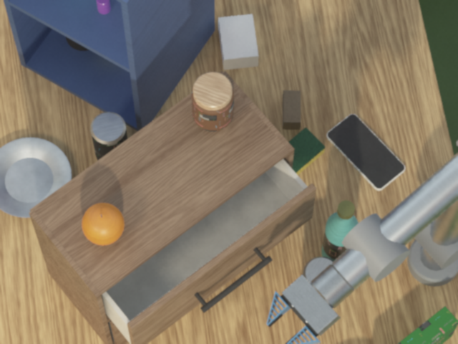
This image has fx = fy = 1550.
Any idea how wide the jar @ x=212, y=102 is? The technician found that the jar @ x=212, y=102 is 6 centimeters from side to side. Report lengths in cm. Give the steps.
Physical size = 6.0 cm (from the question)
Answer: 6.0 cm
